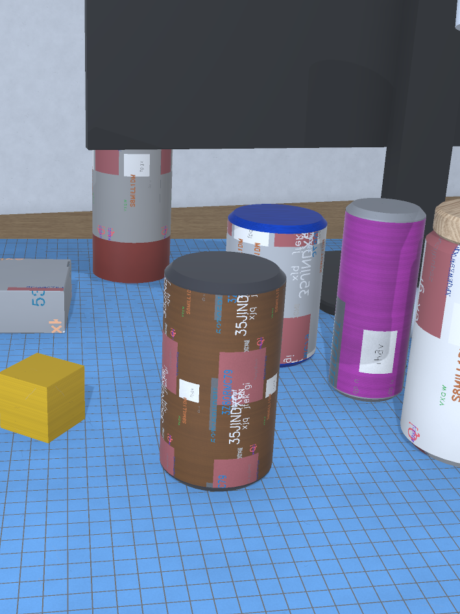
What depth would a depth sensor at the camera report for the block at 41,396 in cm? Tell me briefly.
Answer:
49.1 centimetres or so.
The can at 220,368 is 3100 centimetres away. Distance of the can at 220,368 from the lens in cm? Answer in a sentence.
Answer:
3100 centimetres can't be right. It looks like about 43 centimetres.
